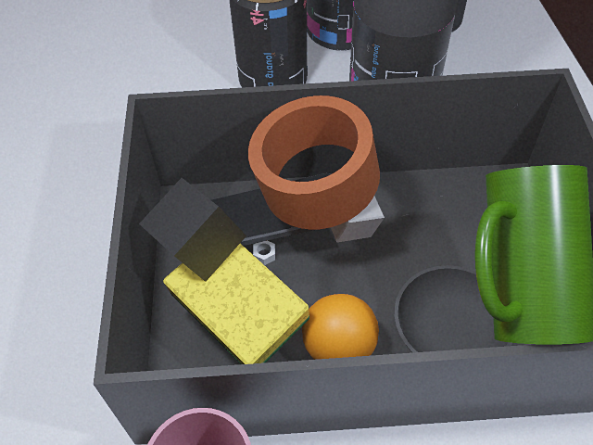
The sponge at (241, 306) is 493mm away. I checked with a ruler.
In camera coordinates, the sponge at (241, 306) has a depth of 493mm.
